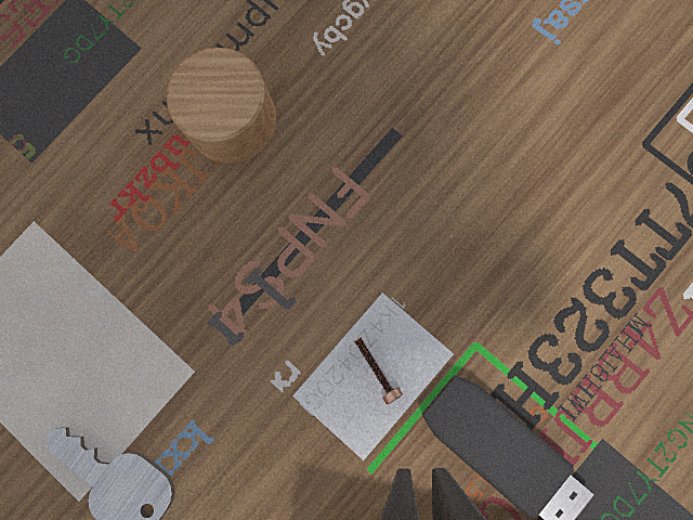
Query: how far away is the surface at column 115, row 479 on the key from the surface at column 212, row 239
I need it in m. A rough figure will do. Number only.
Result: 0.08
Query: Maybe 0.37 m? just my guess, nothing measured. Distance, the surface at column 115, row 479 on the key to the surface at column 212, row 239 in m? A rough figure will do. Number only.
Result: 0.08
